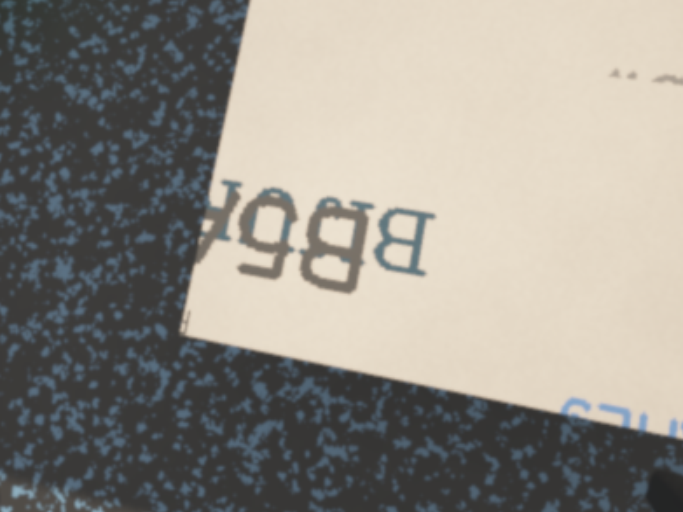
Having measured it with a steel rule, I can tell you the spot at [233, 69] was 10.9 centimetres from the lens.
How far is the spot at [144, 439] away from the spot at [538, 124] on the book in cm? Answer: 7.8 centimetres
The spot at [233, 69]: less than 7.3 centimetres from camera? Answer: No
